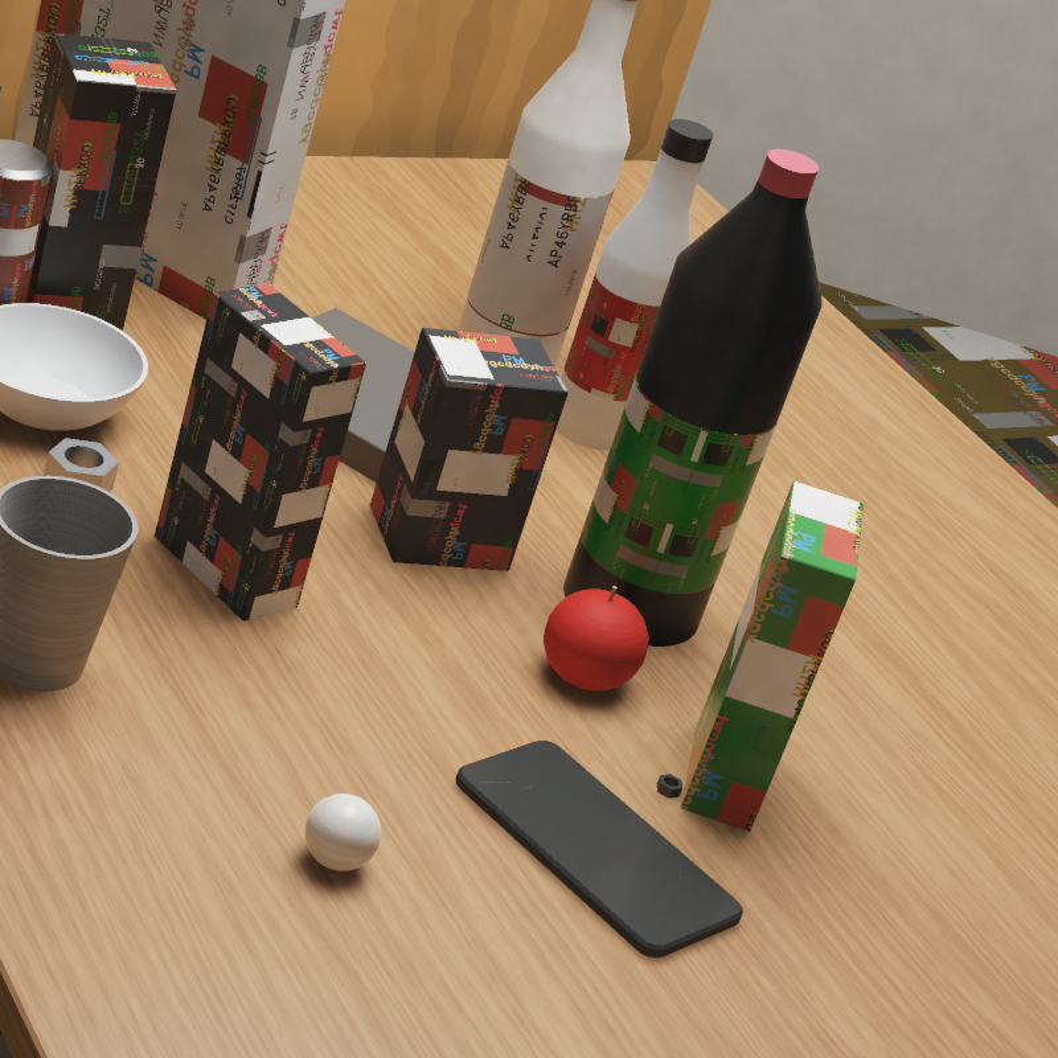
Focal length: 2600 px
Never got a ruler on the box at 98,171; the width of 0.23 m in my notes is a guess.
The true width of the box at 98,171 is 0.07 m.
